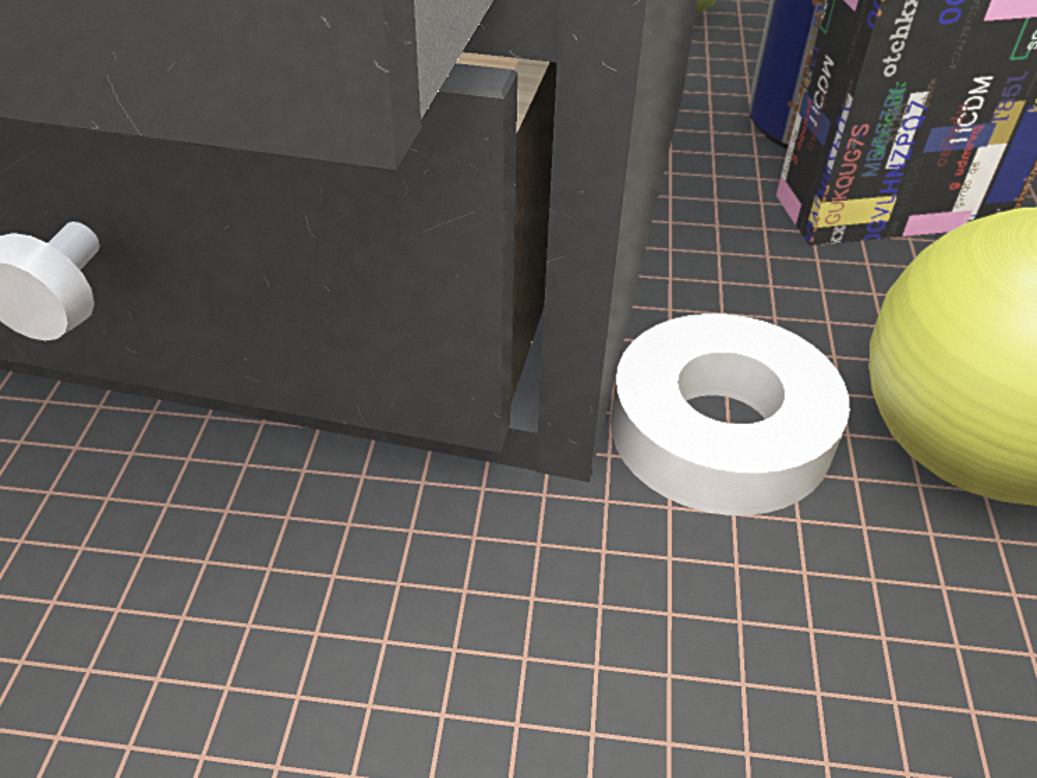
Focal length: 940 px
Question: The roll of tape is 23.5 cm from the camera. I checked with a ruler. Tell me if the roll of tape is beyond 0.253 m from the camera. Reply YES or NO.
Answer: NO.

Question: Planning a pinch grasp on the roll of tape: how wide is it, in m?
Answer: ~0.057 m.

